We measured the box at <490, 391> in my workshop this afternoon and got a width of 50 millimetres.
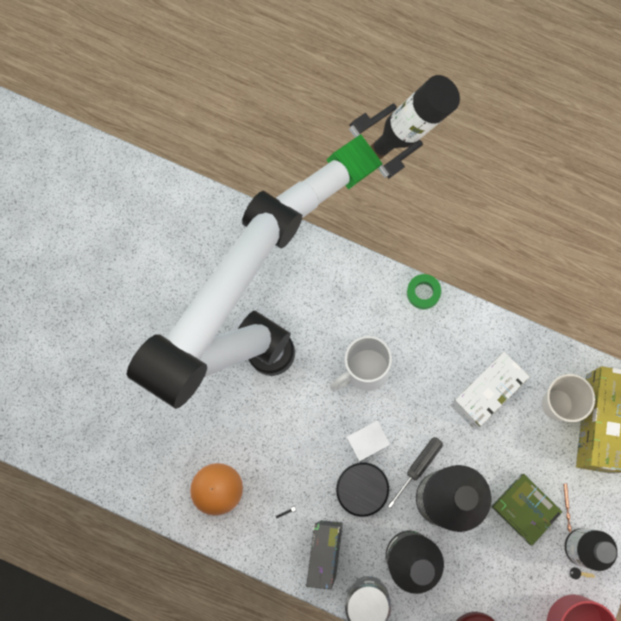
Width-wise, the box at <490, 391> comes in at 50 millimetres.
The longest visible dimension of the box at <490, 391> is 107 millimetres.
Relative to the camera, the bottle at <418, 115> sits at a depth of 1019 millimetres.
